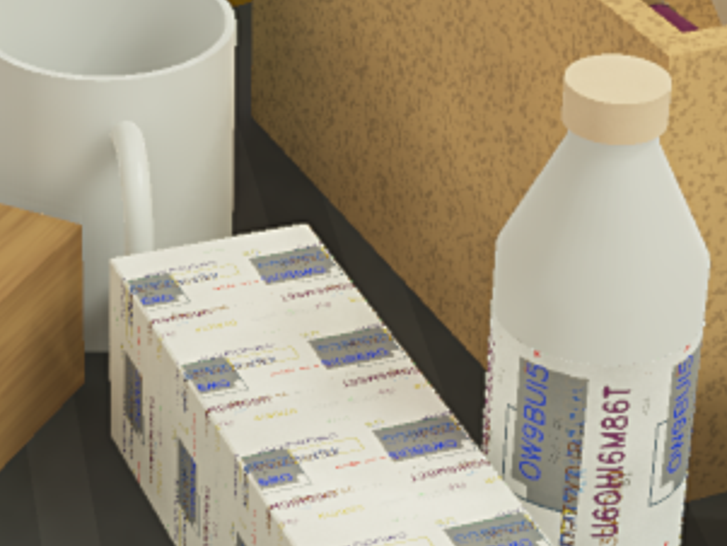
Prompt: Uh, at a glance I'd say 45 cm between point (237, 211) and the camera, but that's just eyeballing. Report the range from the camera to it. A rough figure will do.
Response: 114 cm

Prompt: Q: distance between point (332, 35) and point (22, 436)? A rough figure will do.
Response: 21 cm

